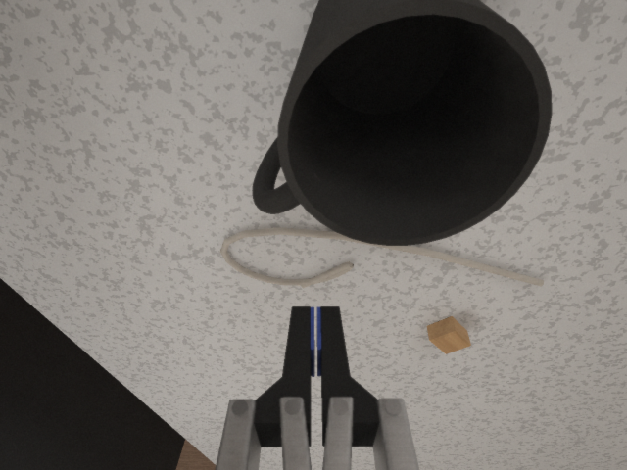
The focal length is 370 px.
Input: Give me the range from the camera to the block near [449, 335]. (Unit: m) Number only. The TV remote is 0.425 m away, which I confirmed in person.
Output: 0.318
